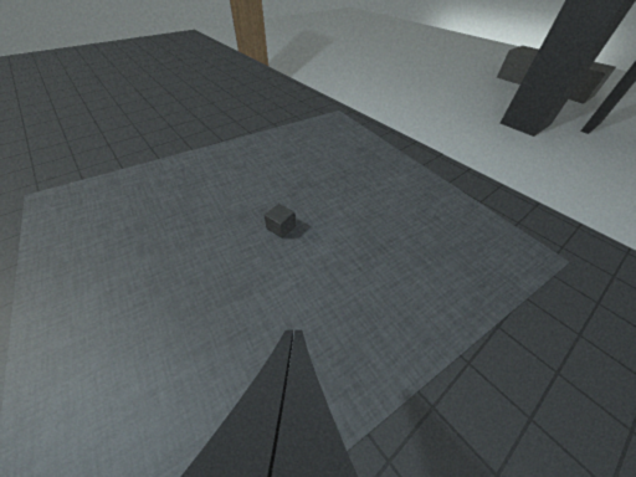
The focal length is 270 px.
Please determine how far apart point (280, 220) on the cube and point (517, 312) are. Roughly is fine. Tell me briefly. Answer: Straight-line distance, point (280, 220) on the cube to point (517, 312): 21cm.
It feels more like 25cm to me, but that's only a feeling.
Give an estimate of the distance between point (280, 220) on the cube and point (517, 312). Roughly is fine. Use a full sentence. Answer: The Euclidean distance from point (280, 220) on the cube to point (517, 312) measures 21cm.
